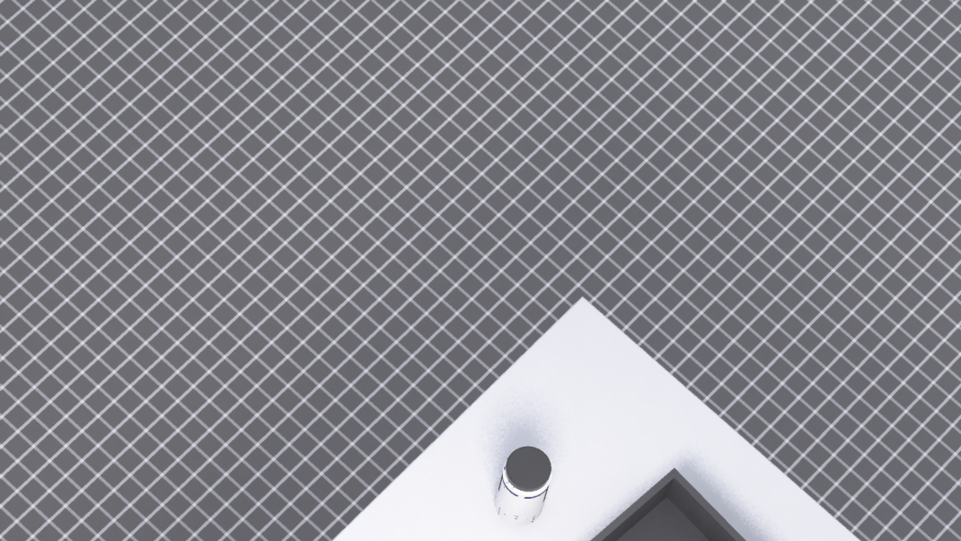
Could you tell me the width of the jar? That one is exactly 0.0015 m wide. I think there's been a mix-up: it looks like 0.06 m, not 0.0015 m.
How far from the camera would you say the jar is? about 4.28 m
